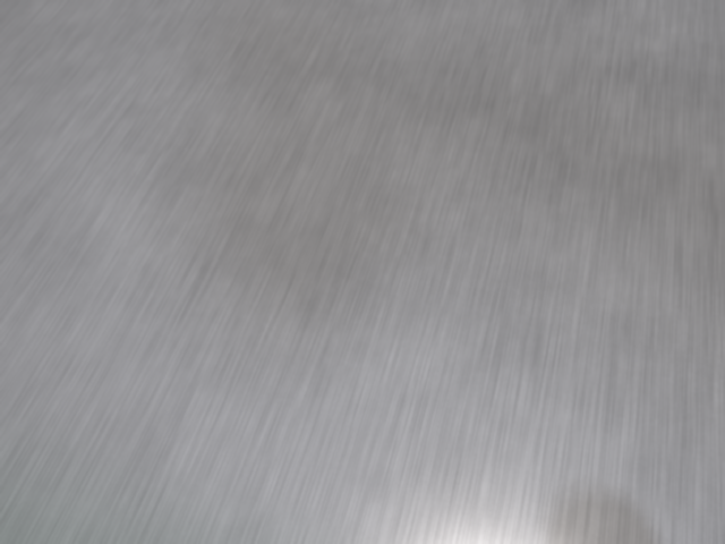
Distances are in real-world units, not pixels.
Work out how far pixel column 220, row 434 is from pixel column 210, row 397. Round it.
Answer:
2 centimetres
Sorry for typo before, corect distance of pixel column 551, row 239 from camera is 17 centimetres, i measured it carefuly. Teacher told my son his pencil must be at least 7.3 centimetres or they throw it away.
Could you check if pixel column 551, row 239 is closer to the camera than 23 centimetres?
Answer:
yes
